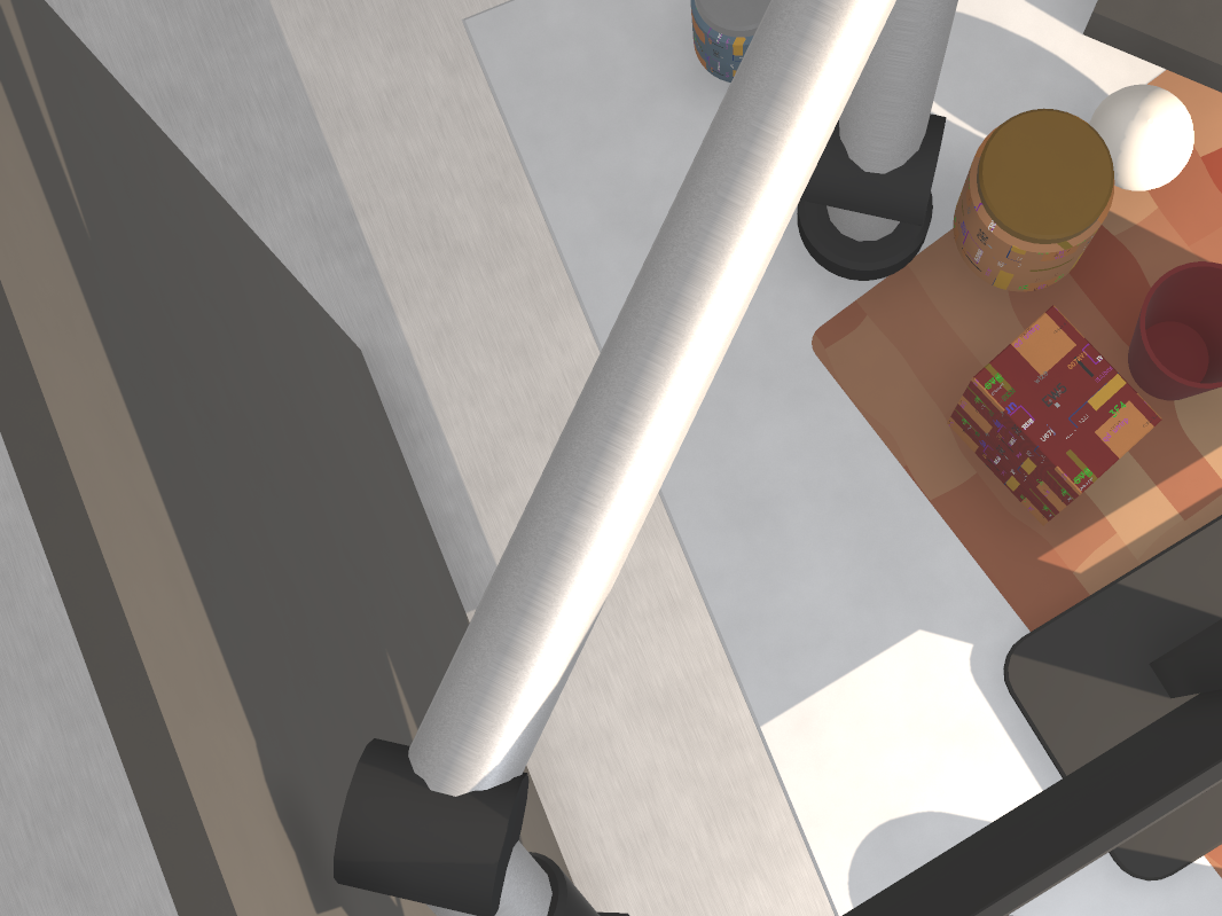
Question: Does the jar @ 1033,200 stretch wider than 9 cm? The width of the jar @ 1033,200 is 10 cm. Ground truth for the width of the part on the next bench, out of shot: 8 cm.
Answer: Yes

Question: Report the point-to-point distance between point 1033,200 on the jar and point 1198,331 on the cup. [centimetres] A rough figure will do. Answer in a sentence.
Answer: I get 21 cm.

